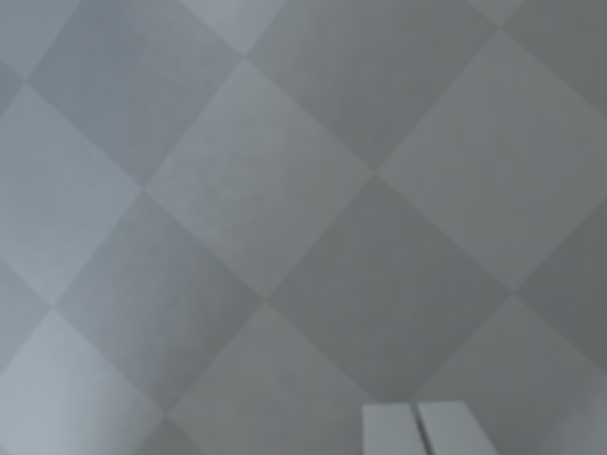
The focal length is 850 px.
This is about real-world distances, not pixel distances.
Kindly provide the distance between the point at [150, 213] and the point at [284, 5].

3.6 cm

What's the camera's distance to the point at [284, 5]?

11.9 cm

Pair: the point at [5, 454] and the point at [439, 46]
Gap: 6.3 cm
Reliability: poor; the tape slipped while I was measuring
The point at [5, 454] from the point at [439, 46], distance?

9.4 cm

